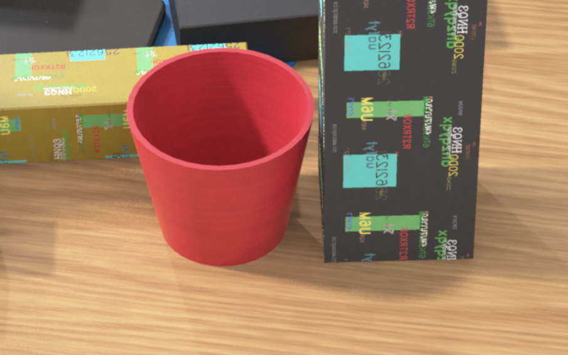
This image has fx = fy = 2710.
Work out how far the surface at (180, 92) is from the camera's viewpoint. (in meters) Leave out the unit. 1.35
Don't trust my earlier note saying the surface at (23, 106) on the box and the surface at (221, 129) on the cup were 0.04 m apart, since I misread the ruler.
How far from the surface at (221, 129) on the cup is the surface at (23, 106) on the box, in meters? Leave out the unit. 0.1
